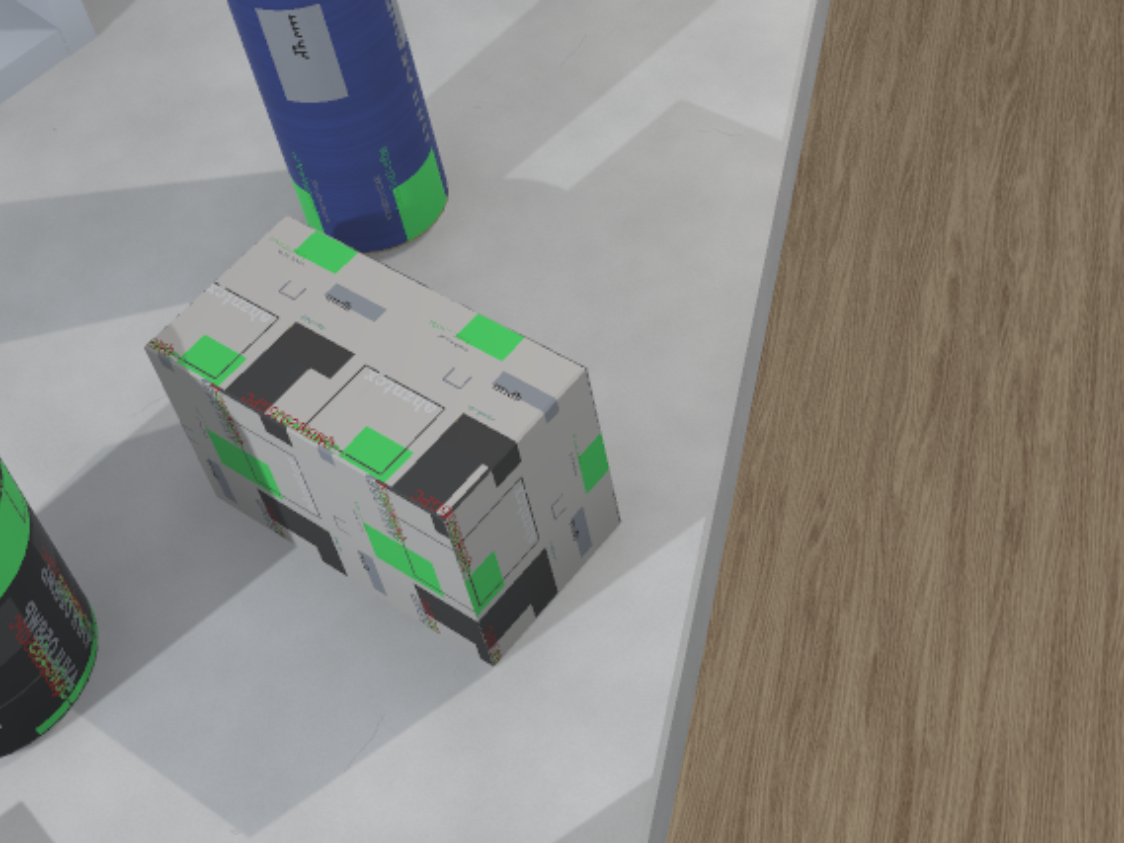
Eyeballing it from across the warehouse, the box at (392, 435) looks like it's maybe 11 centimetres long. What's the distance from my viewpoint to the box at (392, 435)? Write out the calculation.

Physical size ≈ 14.4 cm
Opposite edges: (192, 303), (594, 551)
Size in the image = √((594 − 192)² + (551 − 303)²) = 472 px
Focal length ≈ 2000 px
Depth = focal length × physical size / size in the image = 2000 × 14.4 / 472 = 61.0 cm
